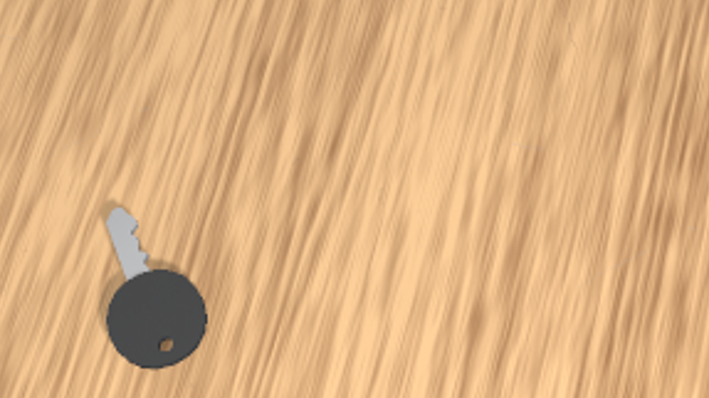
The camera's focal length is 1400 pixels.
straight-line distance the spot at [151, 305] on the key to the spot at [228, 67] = 7 centimeters
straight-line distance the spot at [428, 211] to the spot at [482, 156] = 2 centimeters
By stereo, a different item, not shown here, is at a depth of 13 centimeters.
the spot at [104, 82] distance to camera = 41 centimeters
